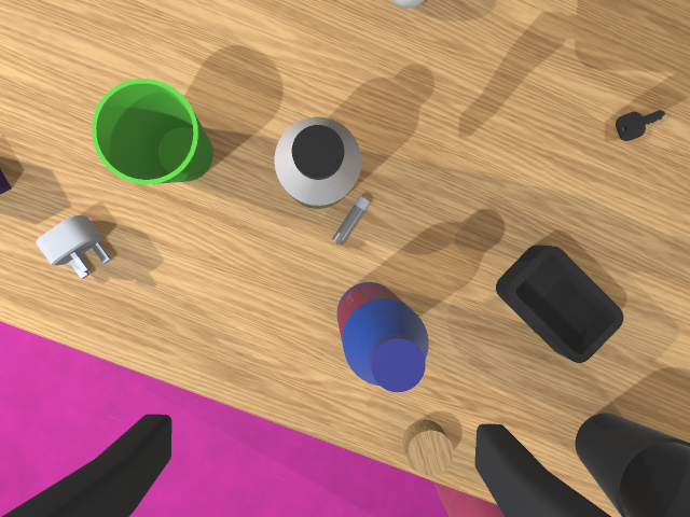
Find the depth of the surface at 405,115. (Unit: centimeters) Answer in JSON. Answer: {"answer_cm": 45.1}
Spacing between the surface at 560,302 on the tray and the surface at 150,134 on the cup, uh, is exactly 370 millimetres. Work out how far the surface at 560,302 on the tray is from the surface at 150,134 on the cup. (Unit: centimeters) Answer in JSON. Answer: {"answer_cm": 37}
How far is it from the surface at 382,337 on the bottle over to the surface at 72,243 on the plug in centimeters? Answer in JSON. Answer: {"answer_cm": 26.2}
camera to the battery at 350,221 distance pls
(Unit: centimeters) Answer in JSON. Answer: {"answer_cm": 44.3}
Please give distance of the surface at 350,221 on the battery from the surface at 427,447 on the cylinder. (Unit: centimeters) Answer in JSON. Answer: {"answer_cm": 20}
